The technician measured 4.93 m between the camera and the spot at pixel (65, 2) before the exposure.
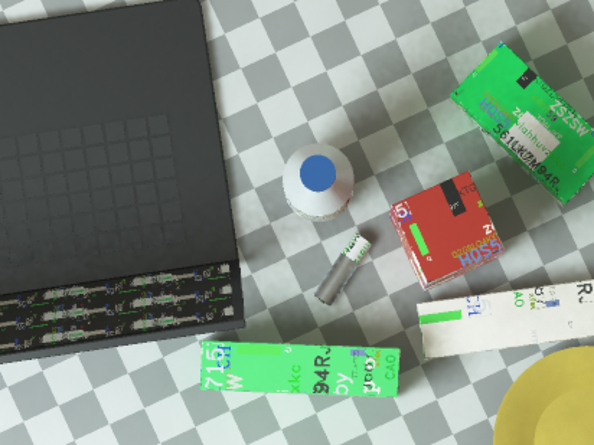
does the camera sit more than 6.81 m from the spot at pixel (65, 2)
no
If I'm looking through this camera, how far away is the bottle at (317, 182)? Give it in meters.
4.69 m
